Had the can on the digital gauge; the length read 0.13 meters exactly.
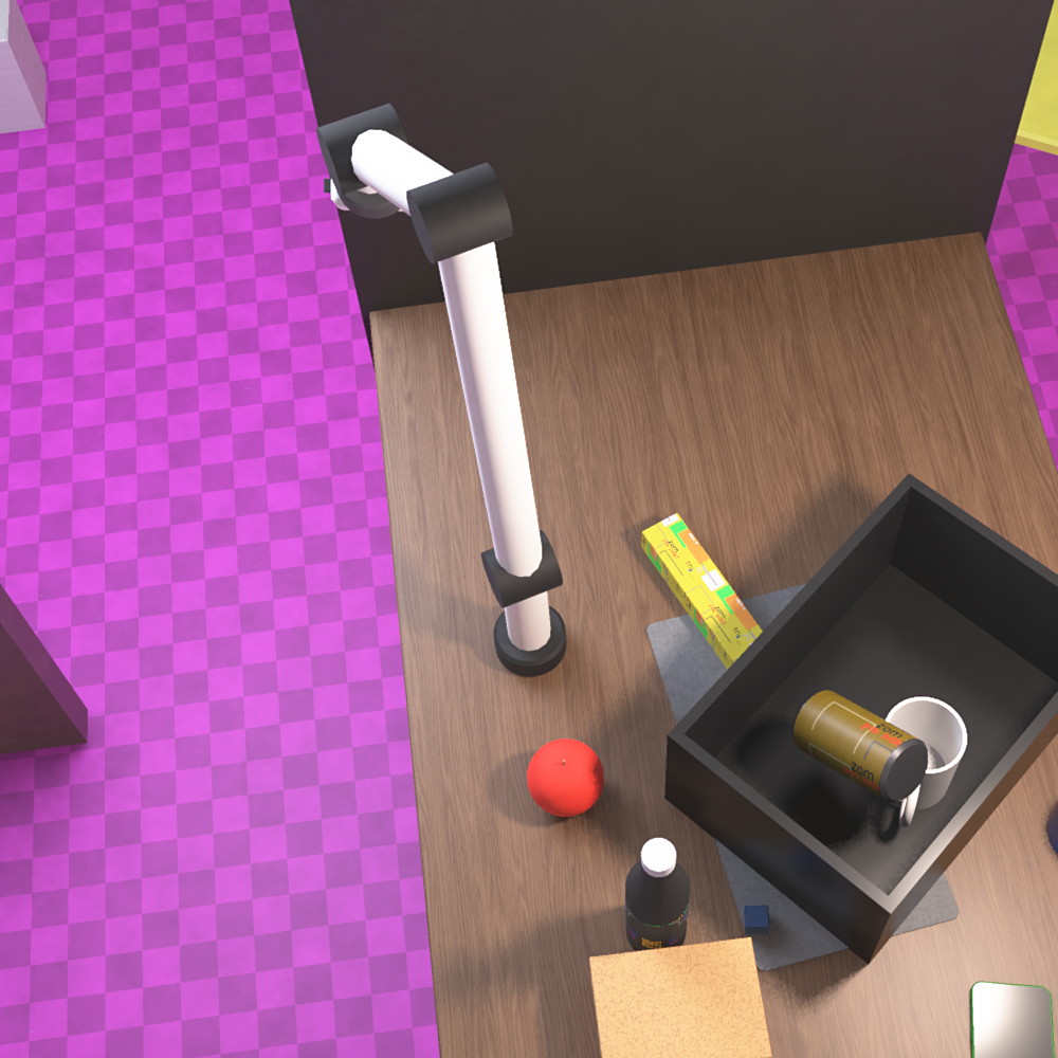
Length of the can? 0.13 meters.
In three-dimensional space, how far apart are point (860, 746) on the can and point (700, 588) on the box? 0.29 meters.
